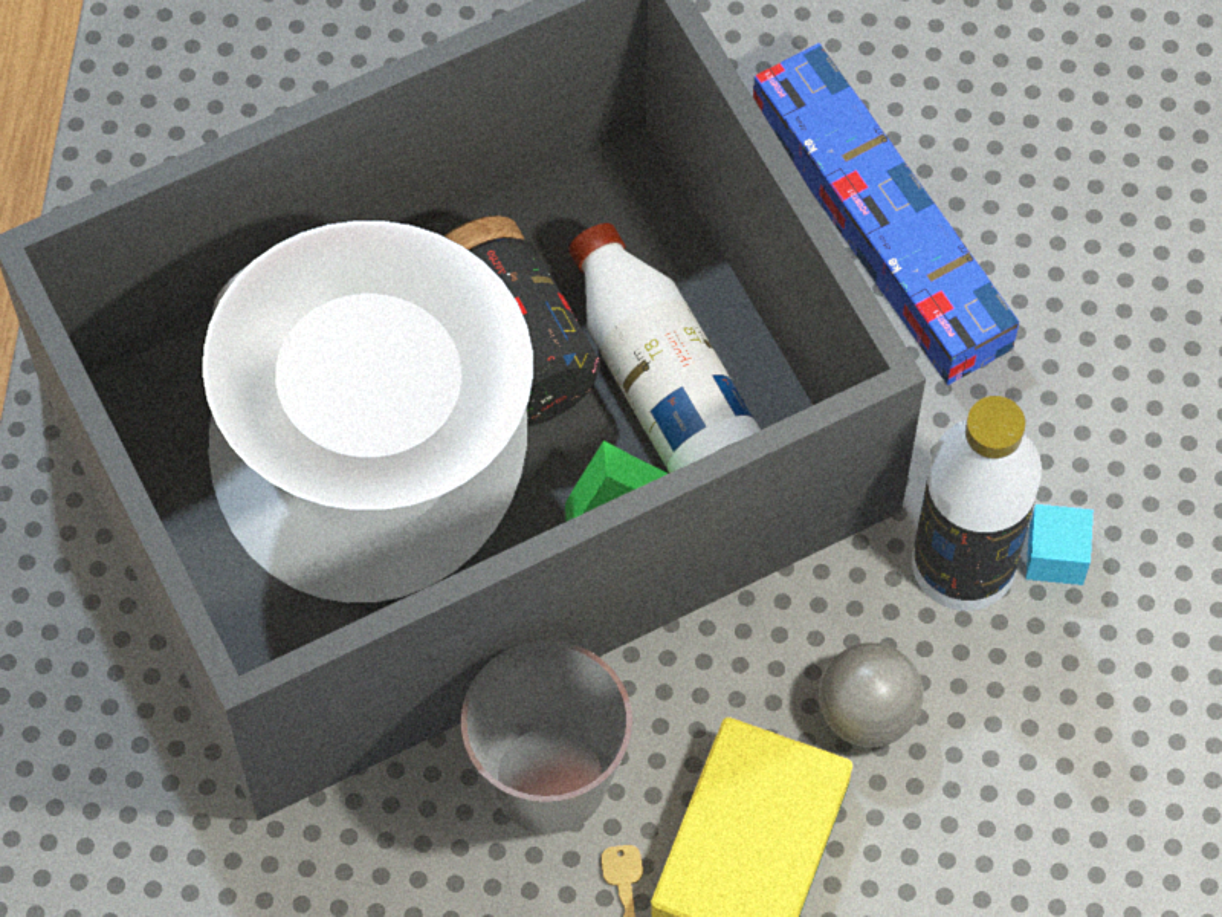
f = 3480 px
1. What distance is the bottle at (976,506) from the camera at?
Looks like 1.82 m.
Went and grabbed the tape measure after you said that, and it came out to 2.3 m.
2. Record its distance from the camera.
According to the information above, 2.3 m.
